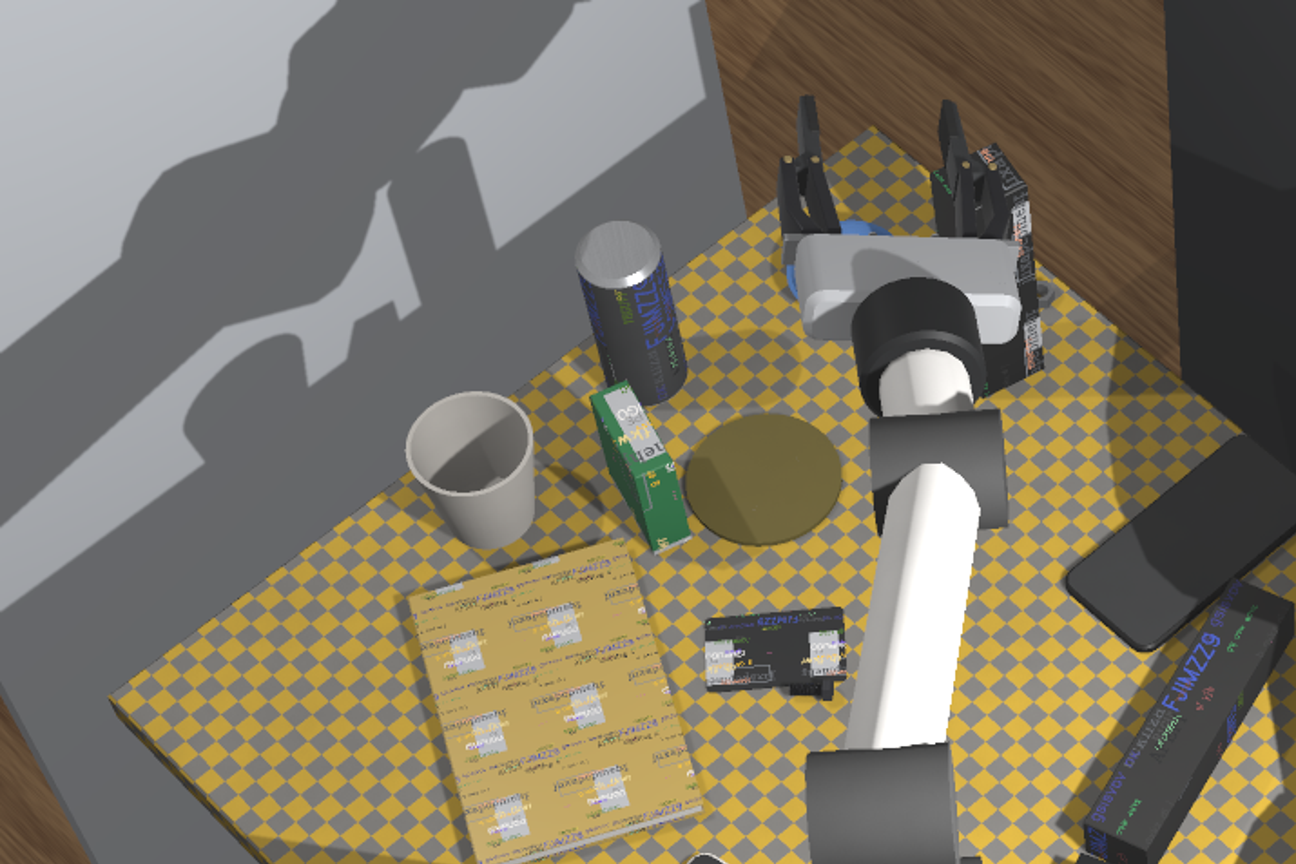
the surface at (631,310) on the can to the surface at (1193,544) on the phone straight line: 0.38 m
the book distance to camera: 2.43 m
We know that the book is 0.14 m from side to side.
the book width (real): 0.14 m
